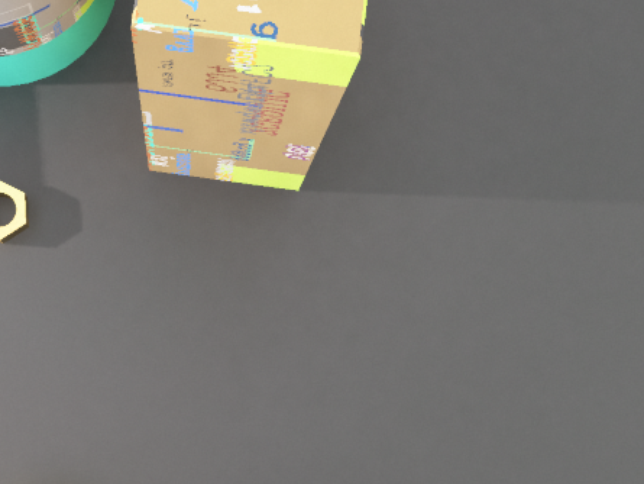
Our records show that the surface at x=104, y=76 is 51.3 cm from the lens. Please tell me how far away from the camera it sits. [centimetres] 51.3
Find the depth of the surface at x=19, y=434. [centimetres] 49.2
